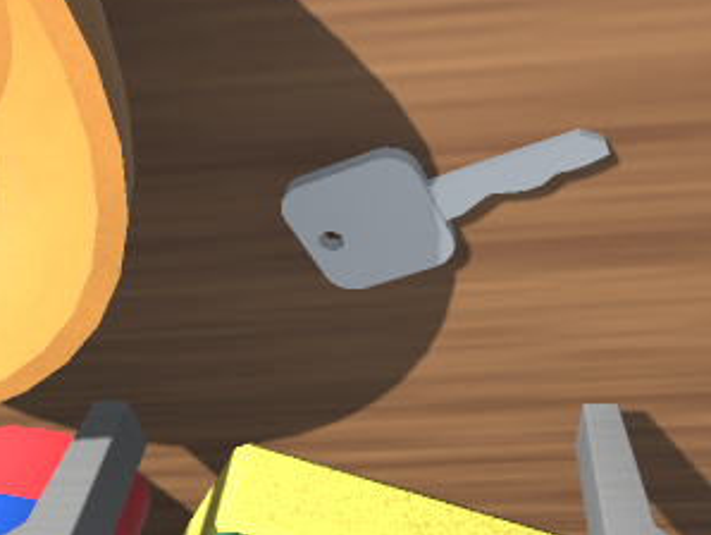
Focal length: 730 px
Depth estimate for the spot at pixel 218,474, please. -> around 17.2 cm
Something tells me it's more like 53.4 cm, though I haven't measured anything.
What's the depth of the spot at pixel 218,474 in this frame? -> around 17.2 cm
